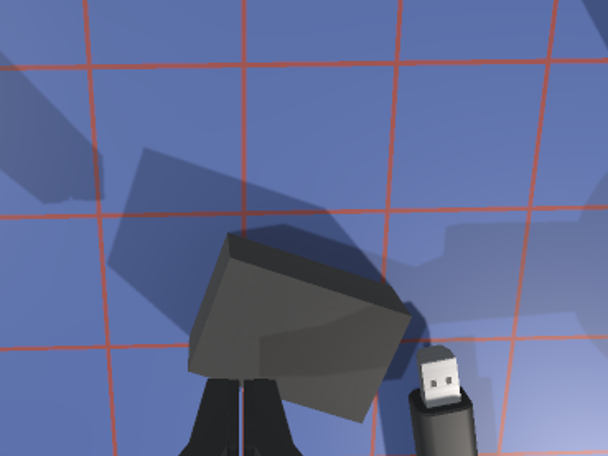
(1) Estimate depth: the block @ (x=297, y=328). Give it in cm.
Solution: 15.5
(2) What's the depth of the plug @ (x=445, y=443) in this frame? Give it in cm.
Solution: 17.4
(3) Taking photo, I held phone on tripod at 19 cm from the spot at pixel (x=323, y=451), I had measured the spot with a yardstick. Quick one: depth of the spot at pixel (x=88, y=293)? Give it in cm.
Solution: 17
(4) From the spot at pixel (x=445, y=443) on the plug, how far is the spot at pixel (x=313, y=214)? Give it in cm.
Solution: 6.3
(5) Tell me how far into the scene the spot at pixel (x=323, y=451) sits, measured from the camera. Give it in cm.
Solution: 19
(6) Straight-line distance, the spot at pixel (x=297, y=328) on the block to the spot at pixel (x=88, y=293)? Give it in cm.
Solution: 5.1
